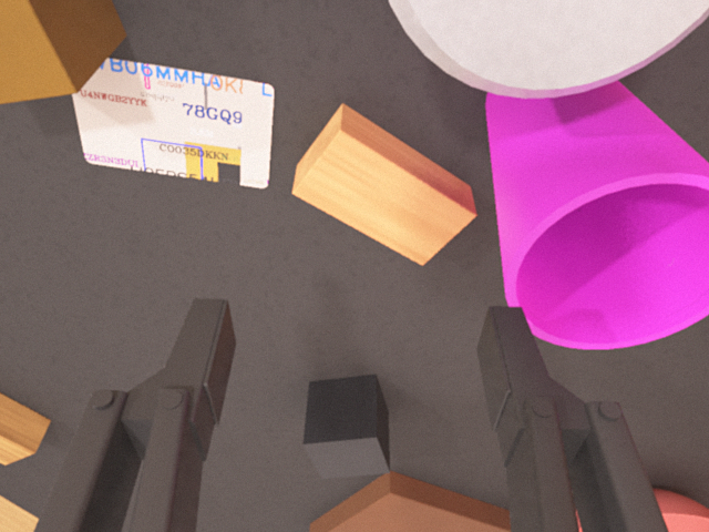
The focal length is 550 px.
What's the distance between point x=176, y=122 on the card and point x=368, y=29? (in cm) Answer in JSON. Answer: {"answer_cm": 9.5}
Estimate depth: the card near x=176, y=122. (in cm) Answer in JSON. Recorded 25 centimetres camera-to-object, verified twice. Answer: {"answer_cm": 25}
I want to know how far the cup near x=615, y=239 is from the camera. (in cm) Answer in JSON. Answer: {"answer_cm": 20.4}
